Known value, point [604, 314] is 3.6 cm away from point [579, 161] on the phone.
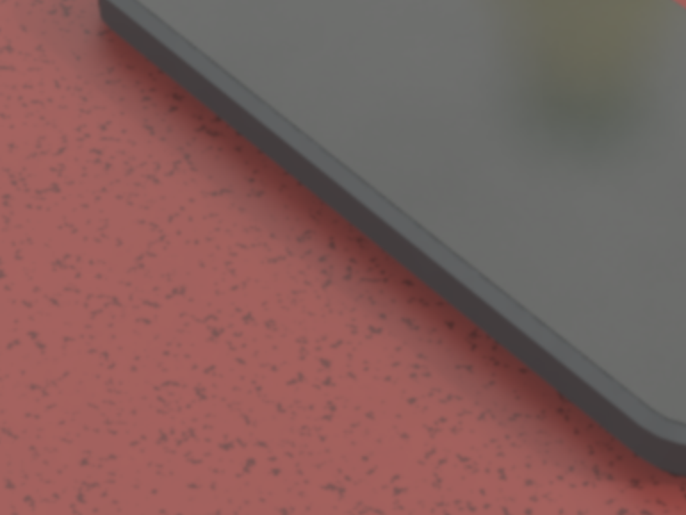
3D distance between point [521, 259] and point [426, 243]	1.3 cm.
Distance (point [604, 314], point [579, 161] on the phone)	3.6 cm.
